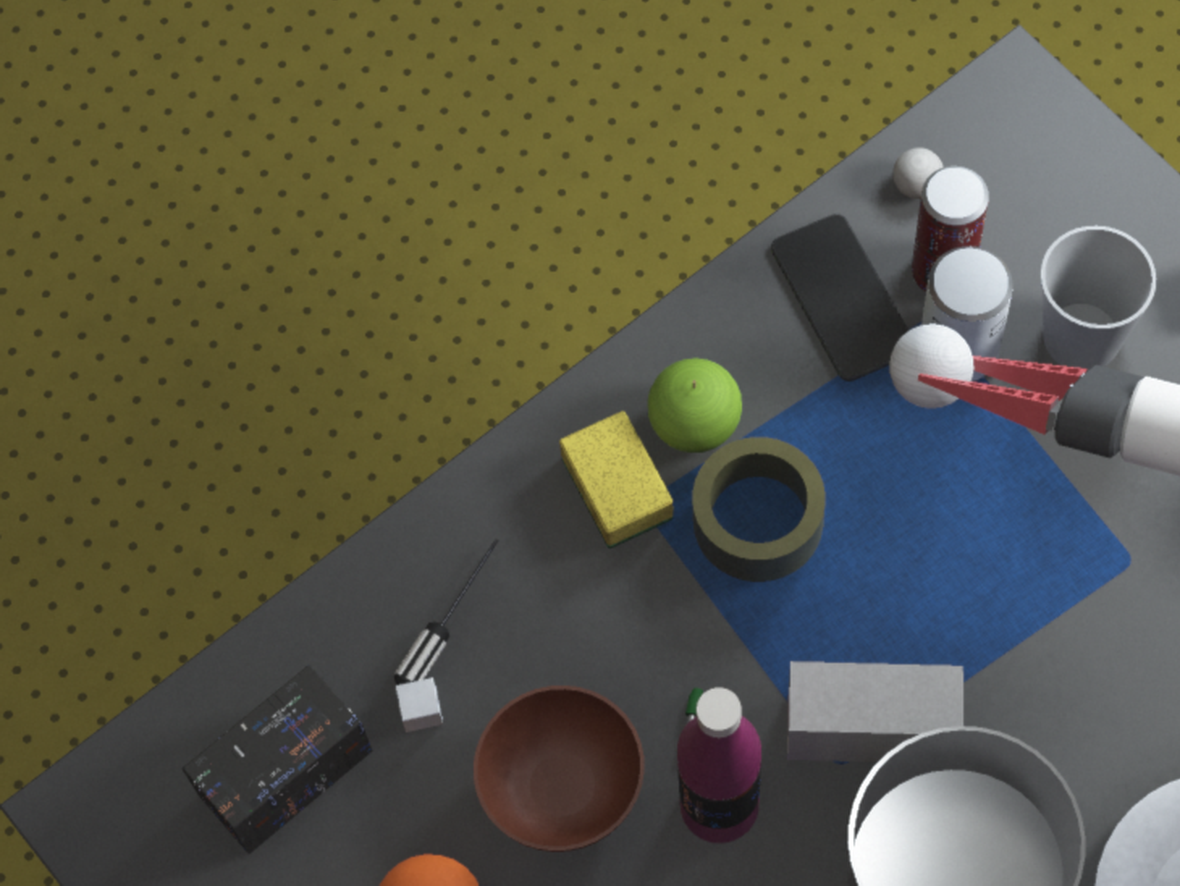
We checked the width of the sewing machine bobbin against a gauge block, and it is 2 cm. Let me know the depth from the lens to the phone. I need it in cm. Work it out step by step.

Physical size ≈ 6.8 cm
Edges: (807, 315), (878, 276)
Apparent size = √((878 − 807)² + (315 − 276)²) = 81 px
Focal length ≈ 2670 px
Distance from the camera = focal length × physical size / apparent size = 2670 × 6.8 / 81 = 224.1 cm
